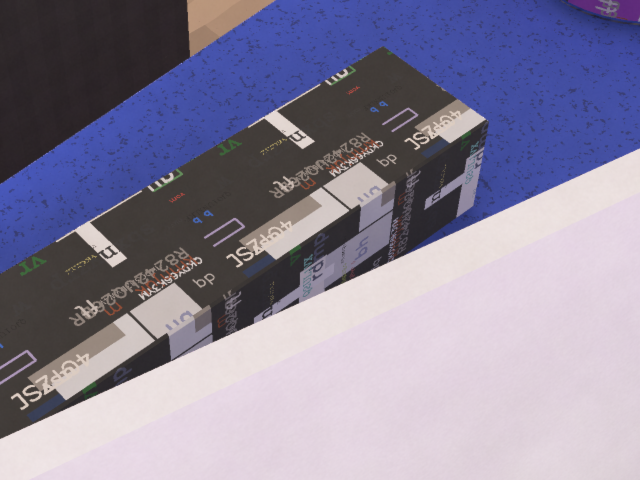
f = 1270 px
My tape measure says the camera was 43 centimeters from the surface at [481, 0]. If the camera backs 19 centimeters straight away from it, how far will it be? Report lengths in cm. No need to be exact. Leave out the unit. 62
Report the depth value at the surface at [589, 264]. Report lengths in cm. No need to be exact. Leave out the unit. 17
